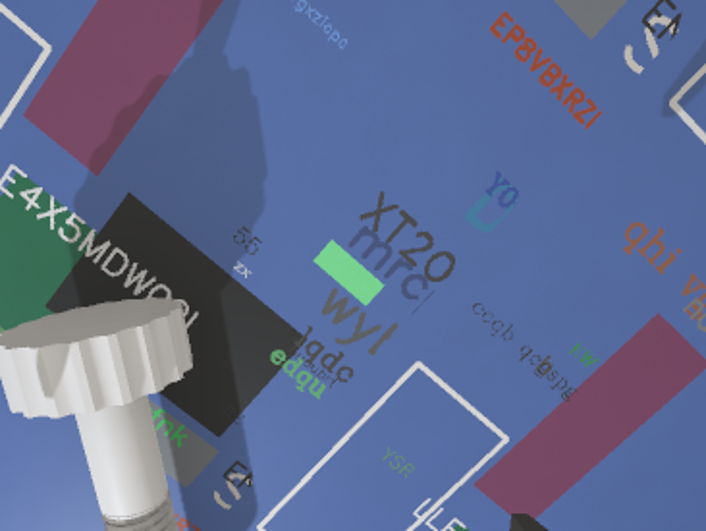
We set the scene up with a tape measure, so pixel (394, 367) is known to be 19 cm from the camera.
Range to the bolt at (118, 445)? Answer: 14.5 cm.
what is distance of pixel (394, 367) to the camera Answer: 19 cm.
